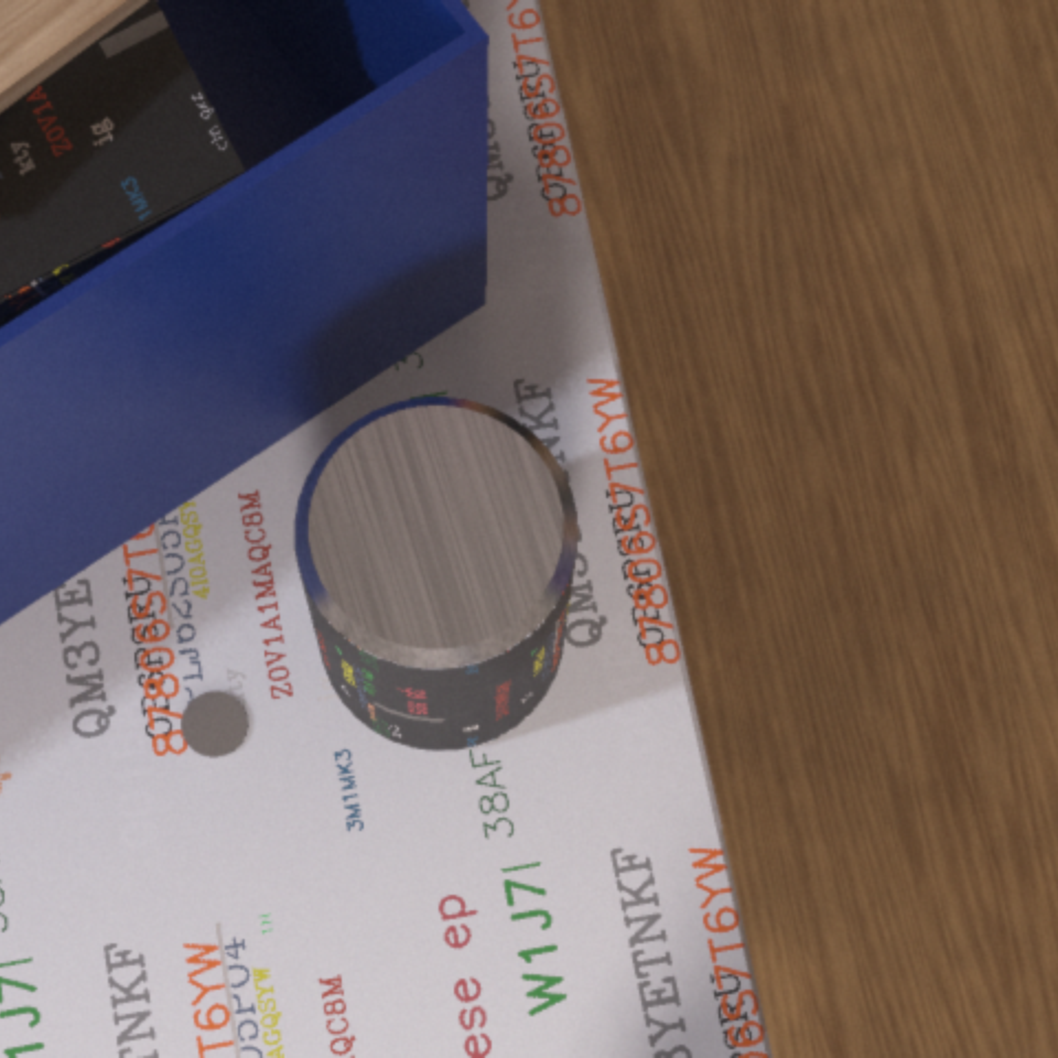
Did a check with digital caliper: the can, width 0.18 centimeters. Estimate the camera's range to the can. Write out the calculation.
0.18 centimeters can't be right, so I'll go by the picture.
Real size ≈ 7.1 cm
Endpoints: (296, 553), (569, 592)
Size in pixels = sqrt((569 - 296)^2 + (592 - 553)^2) = 276 px
Focal length ≈ 2340 px
Distance = focal length * real size / size in pixels = 2340 * 7.1 / 276 = 60.2 cm
